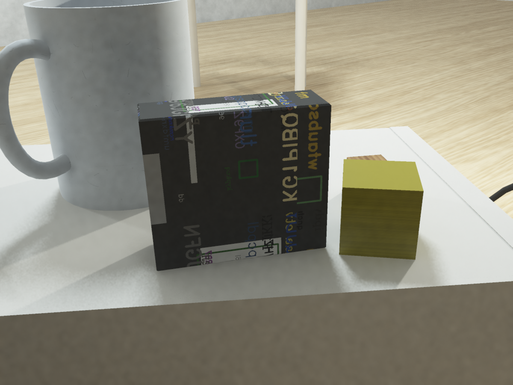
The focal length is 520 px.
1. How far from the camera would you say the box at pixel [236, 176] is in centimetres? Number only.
24
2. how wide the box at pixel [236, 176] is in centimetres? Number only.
8.5
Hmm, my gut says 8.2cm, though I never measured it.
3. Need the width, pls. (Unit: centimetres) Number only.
8.5
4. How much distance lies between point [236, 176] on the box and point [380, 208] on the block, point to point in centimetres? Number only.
7
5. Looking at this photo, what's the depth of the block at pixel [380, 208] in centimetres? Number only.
24.7
